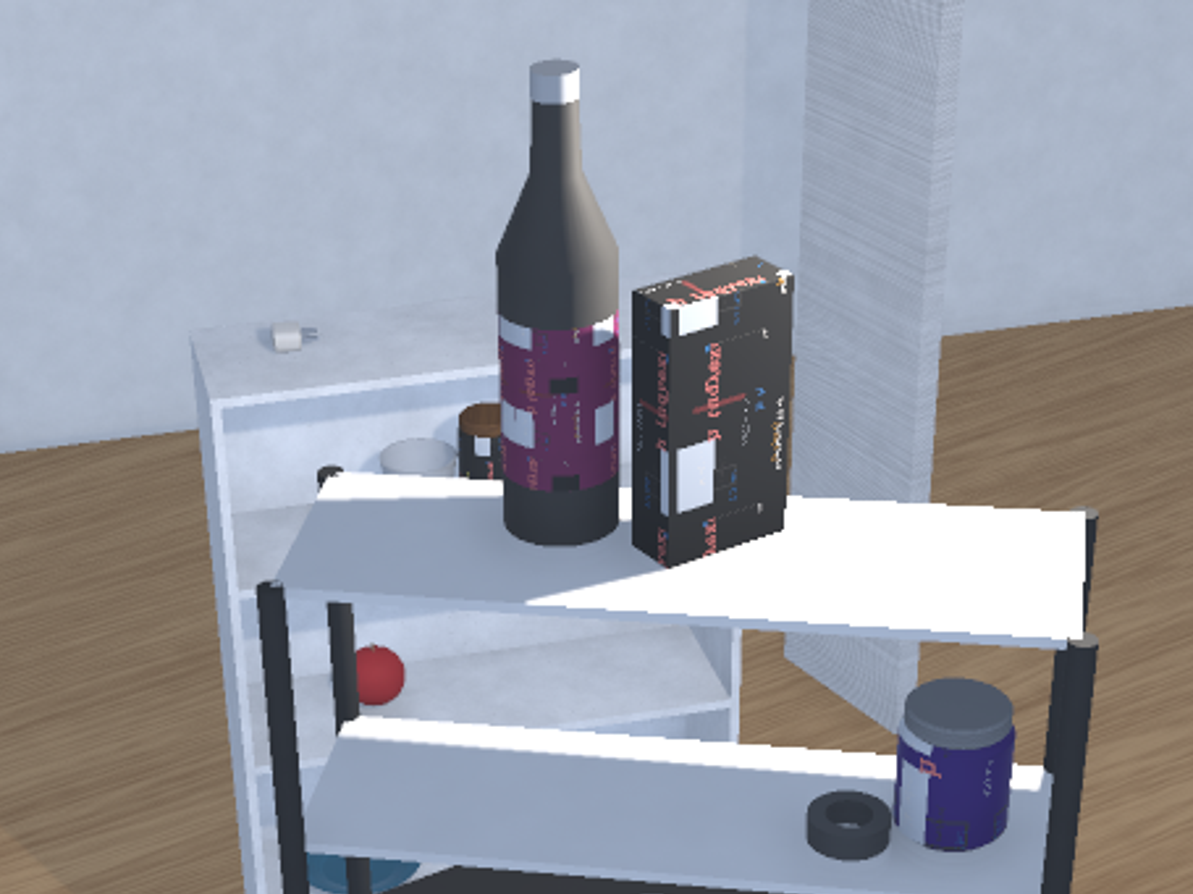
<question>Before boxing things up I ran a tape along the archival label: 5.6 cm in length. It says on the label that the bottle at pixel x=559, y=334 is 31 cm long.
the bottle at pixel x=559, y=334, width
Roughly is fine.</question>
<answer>approximately 7 cm</answer>
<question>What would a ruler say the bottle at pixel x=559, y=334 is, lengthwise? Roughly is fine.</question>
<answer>31 cm</answer>
